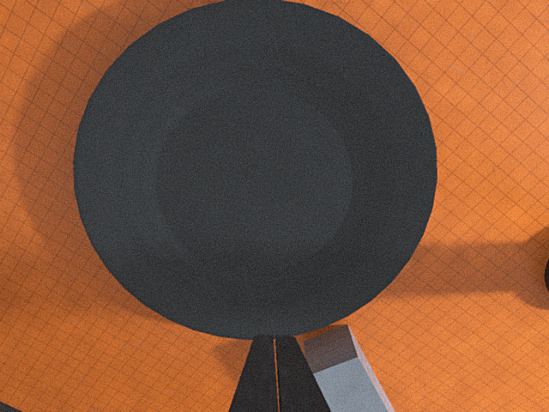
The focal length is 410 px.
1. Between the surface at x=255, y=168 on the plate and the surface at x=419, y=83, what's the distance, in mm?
approx 131 millimetres
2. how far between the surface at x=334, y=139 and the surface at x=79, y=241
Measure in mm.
They're about 225 millimetres apart.
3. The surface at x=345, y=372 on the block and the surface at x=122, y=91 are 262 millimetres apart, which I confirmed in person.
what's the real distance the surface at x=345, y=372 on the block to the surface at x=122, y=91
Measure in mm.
Straight line: 262 millimetres.
